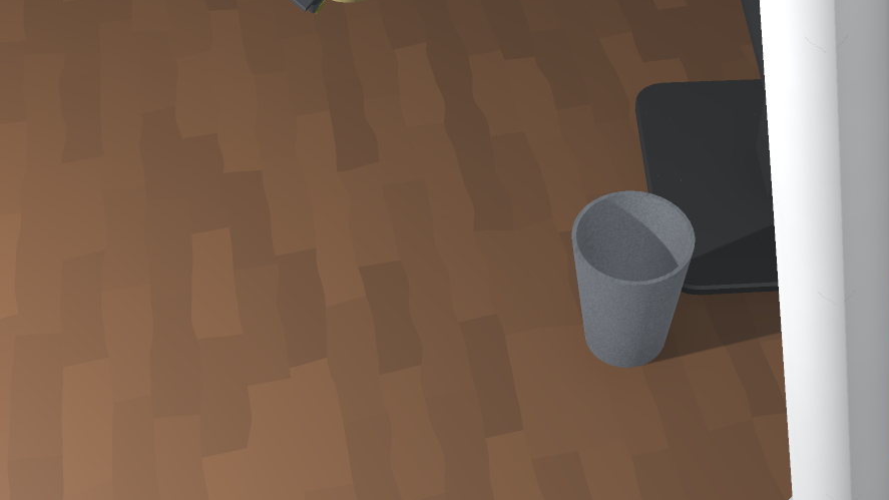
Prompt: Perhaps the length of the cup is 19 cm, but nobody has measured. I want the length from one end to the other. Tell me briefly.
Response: around 12.1 cm

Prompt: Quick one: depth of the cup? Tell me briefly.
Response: 103.4 cm or so.

